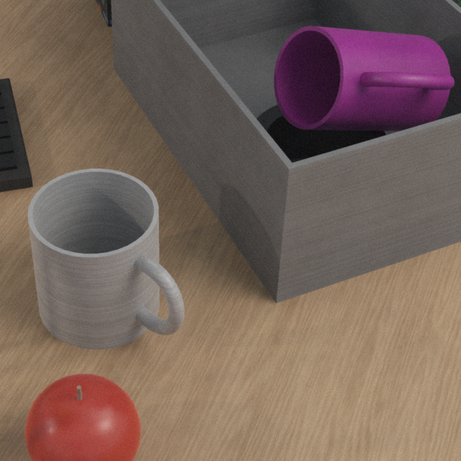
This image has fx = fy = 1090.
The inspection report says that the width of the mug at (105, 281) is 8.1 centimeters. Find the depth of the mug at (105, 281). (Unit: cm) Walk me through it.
Physical span = 8.1 cm (given)
Opposite edges: (34, 273), (158, 244)
Apparent span = sqrt((158 - 34)^2 + (273 - 244)^2) = 127 px
Distance = focal length * physical span / apparent span = 1090 * 8.1 / 127 = 69.5 cm
